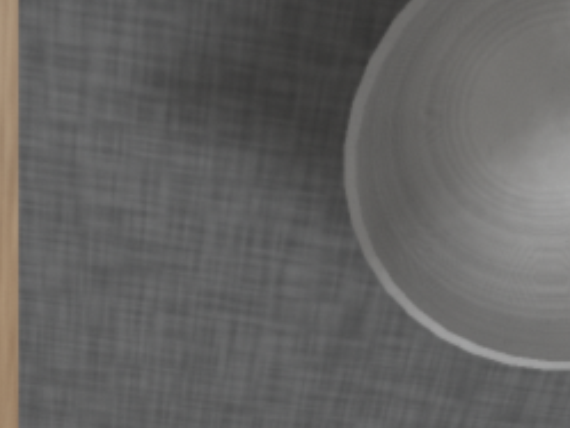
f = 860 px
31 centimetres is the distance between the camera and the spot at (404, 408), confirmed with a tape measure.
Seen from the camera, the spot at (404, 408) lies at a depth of 31 centimetres.
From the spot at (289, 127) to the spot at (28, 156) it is 8.2 centimetres.
